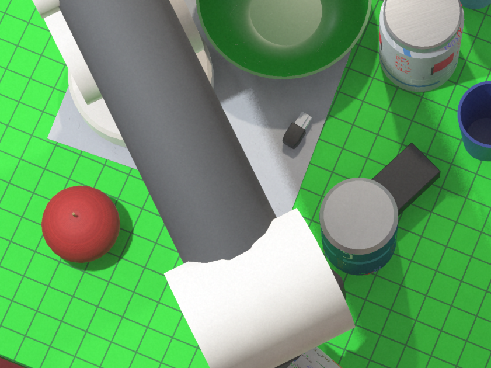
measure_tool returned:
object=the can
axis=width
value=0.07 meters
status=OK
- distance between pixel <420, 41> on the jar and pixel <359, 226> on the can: 0.18 meters
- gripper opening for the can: 0.07 meters
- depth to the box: 1.69 meters
